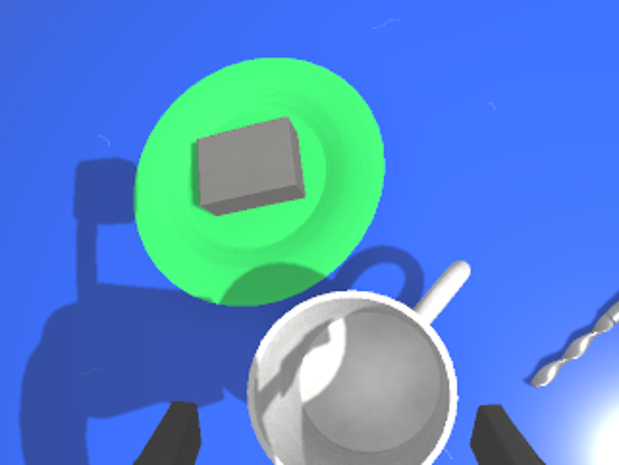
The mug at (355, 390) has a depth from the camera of 25.9 cm.
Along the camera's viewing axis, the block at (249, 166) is 27.9 cm out.
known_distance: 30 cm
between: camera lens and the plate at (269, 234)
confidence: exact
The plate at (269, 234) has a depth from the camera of 30 cm.
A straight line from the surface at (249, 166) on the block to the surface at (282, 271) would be 6.7 cm long.
